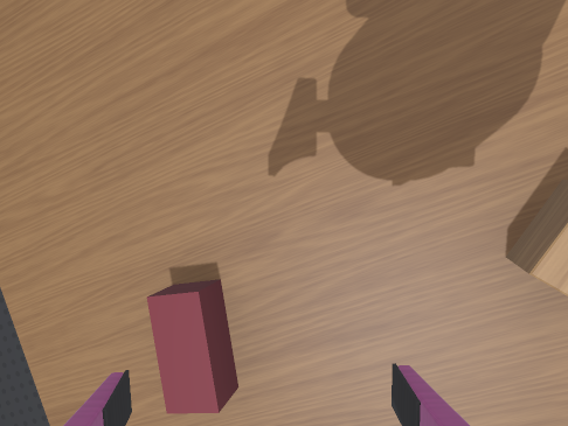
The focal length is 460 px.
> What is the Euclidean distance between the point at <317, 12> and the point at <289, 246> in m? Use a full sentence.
The direct distance between the point at <317, 12> and the point at <289, 246> works out to 0.14 metres.
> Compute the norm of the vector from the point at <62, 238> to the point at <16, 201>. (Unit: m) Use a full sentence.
Going straight from the point at <62, 238> to the point at <16, 201> covers 0.05 metres.
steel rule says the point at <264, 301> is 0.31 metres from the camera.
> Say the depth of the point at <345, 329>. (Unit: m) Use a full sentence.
The range from the camera to the point at <345, 329> is 0.3 metres.
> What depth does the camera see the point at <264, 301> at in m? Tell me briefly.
The point at <264, 301> sits 0.31 metres from the camera.
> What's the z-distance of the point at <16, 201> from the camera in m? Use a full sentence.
The z-distance from the camera to the point at <16, 201> is 0.35 metres.
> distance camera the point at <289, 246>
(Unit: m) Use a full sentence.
The camera is separated from the point at <289, 246> by 0.3 metres.
